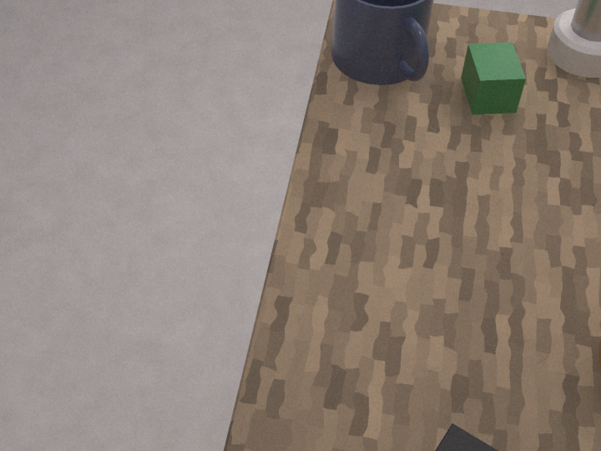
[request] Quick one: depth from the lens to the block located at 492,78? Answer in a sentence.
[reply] In camera coordinates, the block located at 492,78 has a depth of 802 mm.
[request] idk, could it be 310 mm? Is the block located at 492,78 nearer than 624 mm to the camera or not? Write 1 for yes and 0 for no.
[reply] 0
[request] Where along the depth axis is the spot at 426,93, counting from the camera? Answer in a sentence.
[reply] The depth of the spot at 426,93 is 847 mm.
